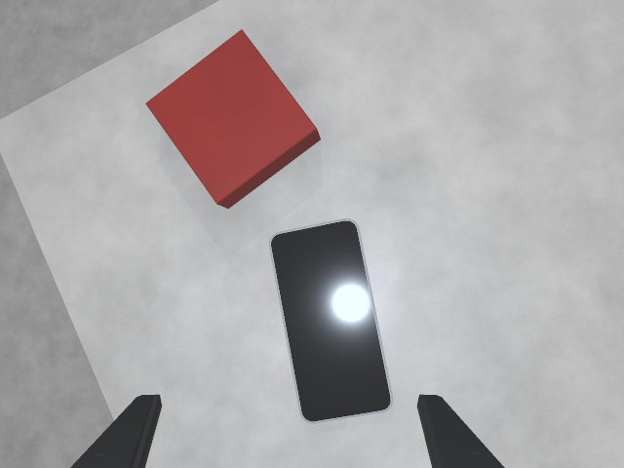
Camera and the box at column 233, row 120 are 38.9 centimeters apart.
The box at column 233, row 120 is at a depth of 38.9 centimeters.
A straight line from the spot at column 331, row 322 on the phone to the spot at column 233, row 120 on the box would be 17.4 centimeters long.
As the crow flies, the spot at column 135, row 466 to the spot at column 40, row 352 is 134.4 centimeters.
